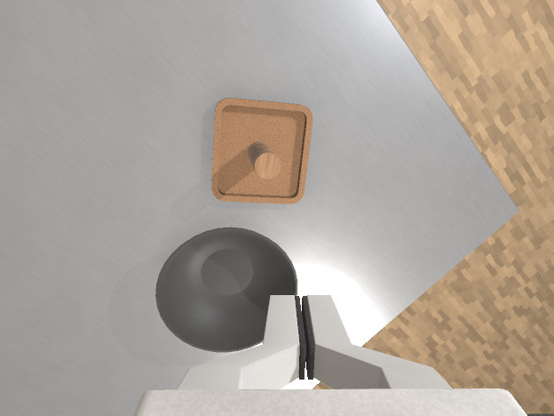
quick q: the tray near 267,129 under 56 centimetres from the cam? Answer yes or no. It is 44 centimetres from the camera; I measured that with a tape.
Yes.
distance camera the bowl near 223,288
50 centimetres from the camera.
